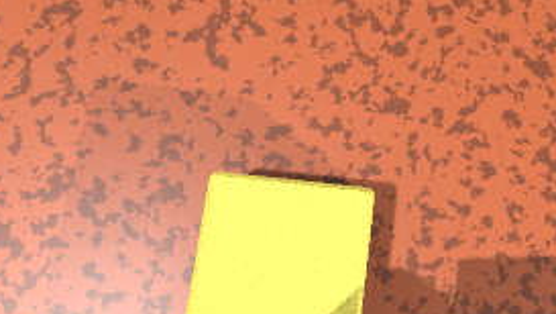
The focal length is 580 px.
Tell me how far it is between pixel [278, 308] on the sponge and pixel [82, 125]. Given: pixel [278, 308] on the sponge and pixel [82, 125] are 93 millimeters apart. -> 93 millimeters
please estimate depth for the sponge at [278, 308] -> approximately 176 millimeters
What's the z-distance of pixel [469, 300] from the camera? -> approximately 192 millimeters
